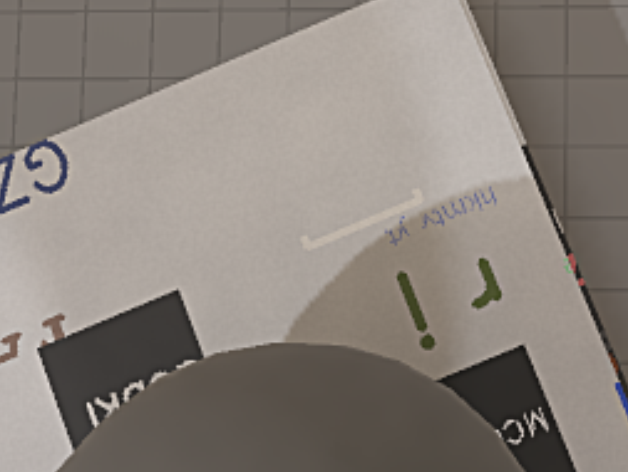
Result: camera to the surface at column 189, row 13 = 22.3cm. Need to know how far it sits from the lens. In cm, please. According to the information above, 22.3cm.
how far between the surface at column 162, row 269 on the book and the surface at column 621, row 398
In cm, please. I get 7.6cm.
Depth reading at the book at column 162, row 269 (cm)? It's 18.6cm away.
